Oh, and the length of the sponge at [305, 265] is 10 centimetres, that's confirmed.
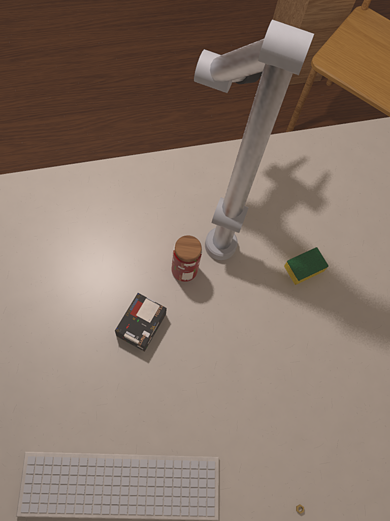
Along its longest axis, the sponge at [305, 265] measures 10 centimetres.
